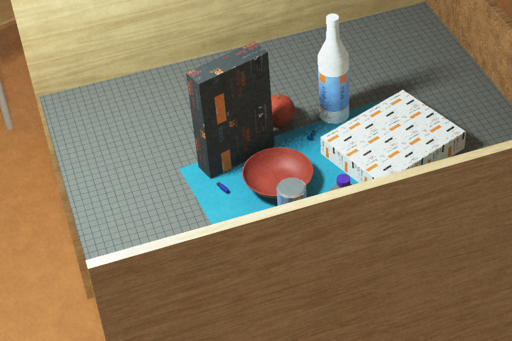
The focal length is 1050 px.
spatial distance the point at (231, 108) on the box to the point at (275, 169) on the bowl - 0.2 meters
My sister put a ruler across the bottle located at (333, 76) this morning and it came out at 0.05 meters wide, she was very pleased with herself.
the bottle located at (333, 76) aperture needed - 0.05 meters
